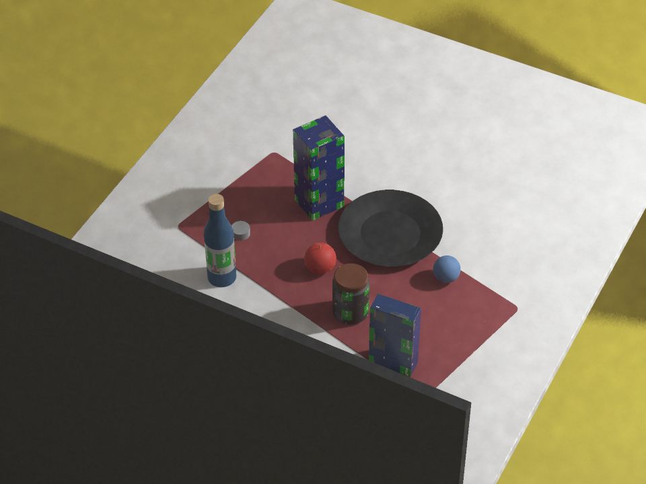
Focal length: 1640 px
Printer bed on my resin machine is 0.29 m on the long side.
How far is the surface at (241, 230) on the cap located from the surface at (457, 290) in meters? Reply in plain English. Roughly 0.47 m in a straight line.
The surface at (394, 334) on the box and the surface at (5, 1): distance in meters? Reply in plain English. 2.49 m or so.
